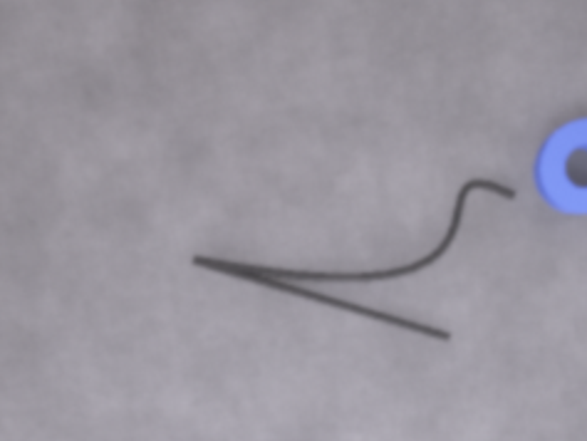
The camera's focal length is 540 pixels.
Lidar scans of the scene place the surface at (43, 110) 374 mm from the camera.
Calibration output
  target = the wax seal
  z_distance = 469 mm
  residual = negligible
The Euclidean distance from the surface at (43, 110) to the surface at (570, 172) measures 324 mm.
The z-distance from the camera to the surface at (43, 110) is 374 mm.
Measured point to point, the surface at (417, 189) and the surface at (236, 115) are 119 mm apart.
